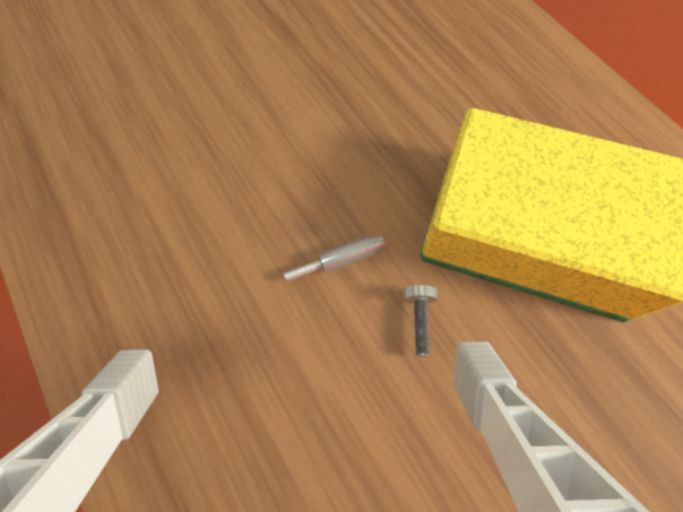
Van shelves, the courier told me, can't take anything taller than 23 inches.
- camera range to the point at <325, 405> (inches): 6.7
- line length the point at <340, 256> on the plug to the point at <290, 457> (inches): 3.3
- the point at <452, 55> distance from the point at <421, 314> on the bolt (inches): 6.1
